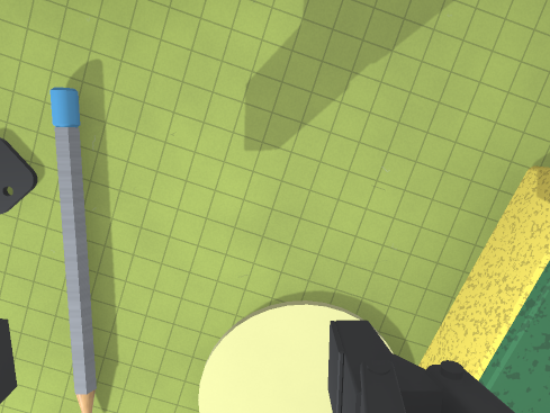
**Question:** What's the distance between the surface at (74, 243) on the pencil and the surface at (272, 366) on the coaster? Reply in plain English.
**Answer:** Looks like 9.3 centimetres.

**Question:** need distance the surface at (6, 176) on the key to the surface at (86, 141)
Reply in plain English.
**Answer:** It comes to 3.3 centimetres.

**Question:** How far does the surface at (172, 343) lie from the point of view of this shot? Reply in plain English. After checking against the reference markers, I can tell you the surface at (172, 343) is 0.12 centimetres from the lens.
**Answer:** It looks closer to 16.8 centimetres, so I'd double-check that 0.12 centimetres.

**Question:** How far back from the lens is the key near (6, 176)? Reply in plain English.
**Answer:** Looks like 15.2 centimetres.

